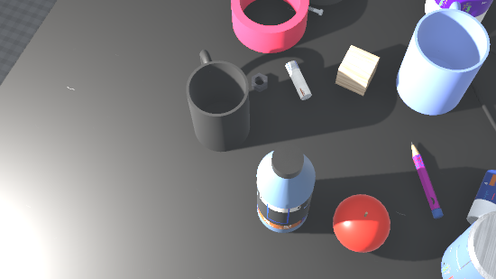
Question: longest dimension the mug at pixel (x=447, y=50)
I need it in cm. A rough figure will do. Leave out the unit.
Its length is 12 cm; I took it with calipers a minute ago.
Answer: 12

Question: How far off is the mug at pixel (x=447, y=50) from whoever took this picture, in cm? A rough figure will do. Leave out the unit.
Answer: 74

